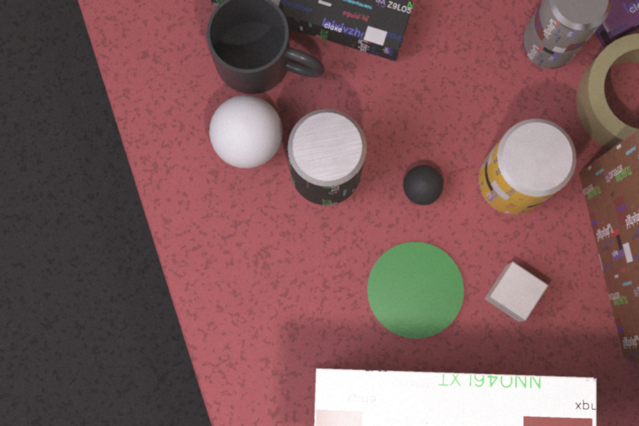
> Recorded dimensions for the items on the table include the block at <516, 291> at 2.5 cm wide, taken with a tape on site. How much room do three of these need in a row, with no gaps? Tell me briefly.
That would be 7.5 cm.
